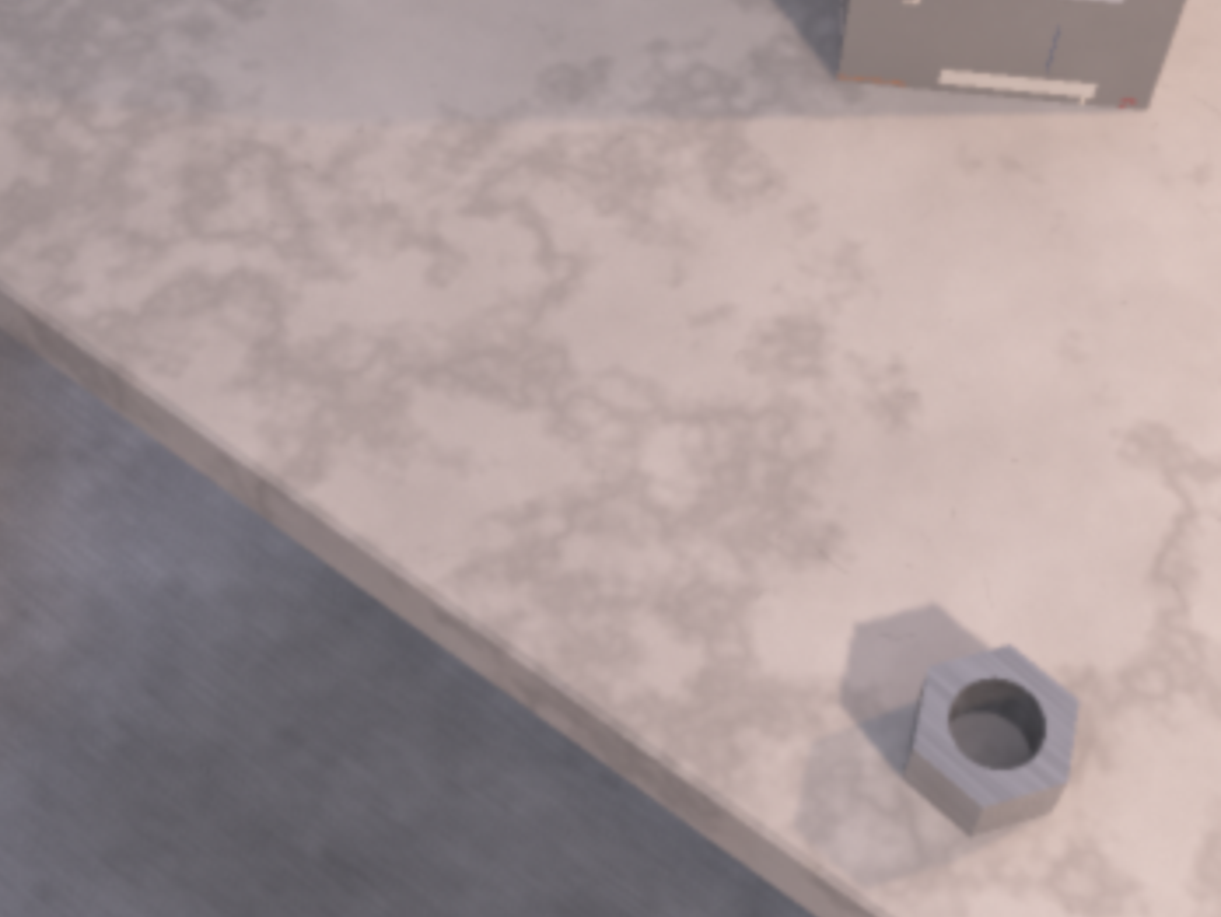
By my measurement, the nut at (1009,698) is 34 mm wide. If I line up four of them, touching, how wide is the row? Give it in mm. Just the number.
136
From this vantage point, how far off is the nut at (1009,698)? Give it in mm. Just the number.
441
